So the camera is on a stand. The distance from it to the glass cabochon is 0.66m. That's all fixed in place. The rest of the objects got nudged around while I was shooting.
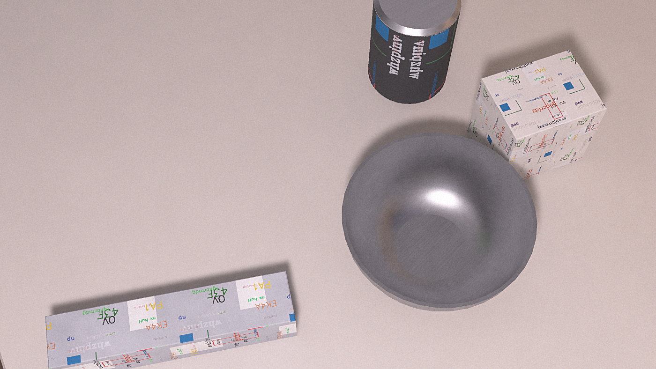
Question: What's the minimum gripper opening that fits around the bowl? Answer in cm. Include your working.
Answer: Distance ≈ 70.1 cm
Opposite edges: (342, 221), (536, 221)
Span in the image = 536 − 342 = 194 px
Focal length ≈ 890 px
Physical span = distance × span in the image ÷ focal length = 70.1 × 194 ÷ 890 = 15.3 cm
